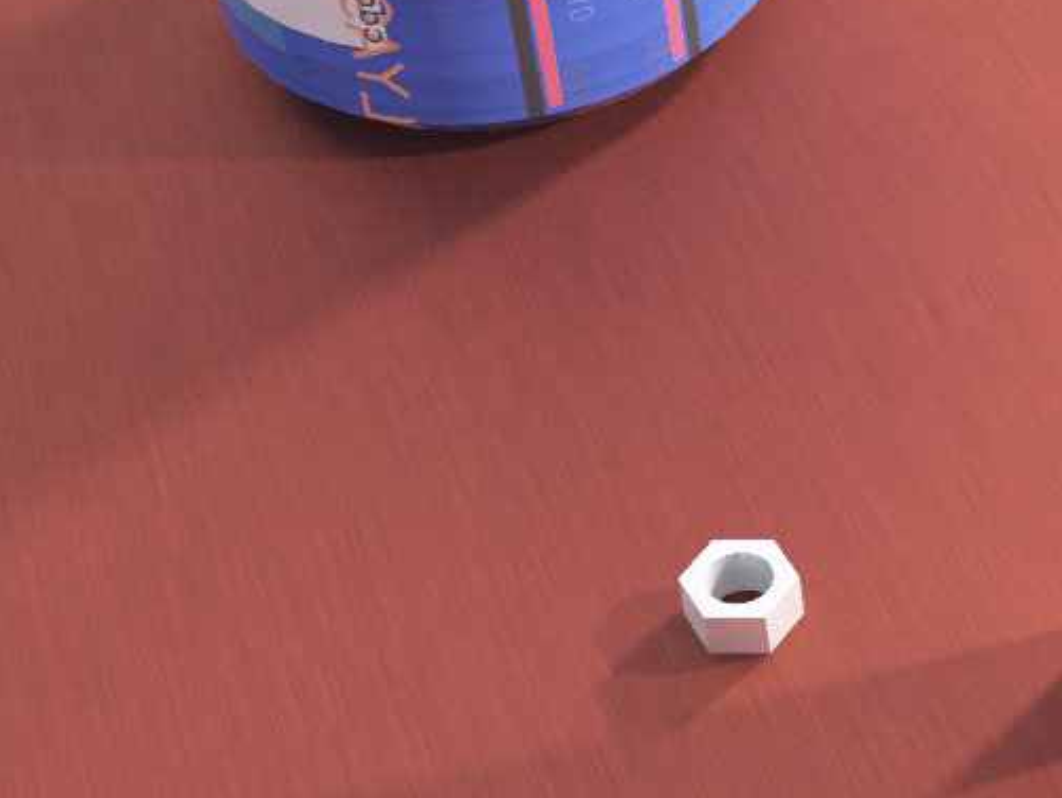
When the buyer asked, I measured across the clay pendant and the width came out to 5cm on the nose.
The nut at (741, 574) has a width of 1.4cm.
